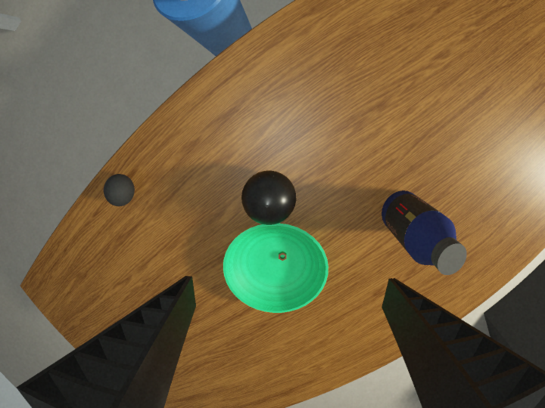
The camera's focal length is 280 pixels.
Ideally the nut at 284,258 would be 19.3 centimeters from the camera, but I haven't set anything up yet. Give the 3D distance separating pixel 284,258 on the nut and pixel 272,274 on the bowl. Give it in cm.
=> approx 3 centimeters
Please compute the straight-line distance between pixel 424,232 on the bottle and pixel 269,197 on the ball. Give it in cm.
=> Straight line: 14.6 centimeters.
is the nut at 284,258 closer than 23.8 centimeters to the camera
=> no
